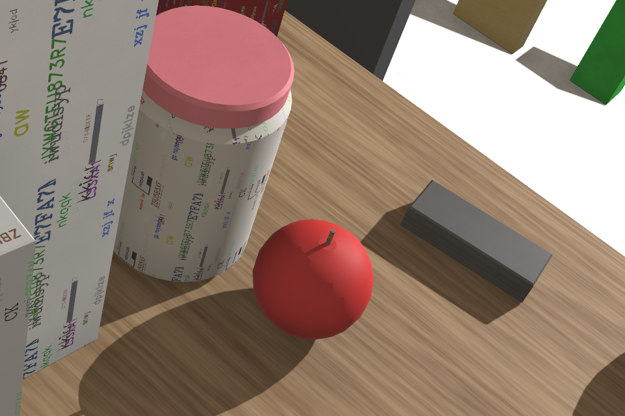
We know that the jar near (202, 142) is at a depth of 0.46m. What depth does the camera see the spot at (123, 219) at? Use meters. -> That's 0.517m.
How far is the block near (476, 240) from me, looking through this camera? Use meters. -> It's 0.6m away.
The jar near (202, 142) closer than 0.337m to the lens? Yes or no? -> No.
